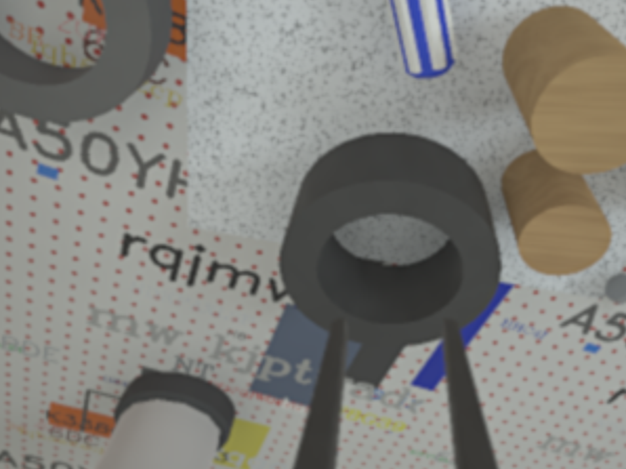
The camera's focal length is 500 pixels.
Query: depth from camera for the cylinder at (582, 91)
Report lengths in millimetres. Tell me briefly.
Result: 164 mm, roughly.
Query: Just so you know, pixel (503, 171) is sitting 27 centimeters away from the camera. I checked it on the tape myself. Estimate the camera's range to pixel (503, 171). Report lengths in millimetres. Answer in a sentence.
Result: That's given as 270 mm.
